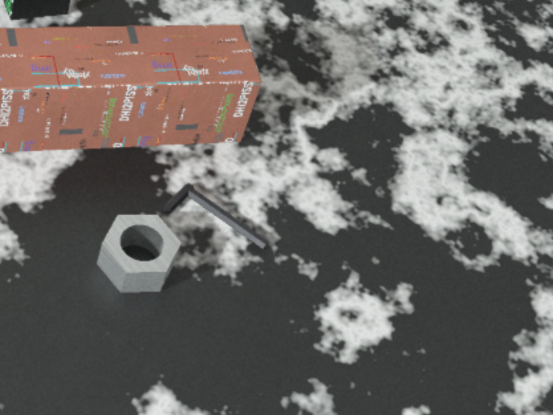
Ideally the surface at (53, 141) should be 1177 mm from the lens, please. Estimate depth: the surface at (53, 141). 674 mm
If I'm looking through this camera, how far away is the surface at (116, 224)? 642 mm
